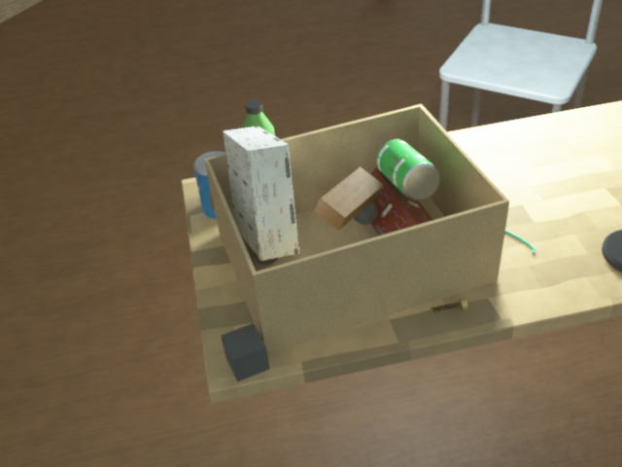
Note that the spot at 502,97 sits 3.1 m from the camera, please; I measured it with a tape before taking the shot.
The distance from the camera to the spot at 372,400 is 1.99 m.
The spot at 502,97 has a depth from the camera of 3.1 m.
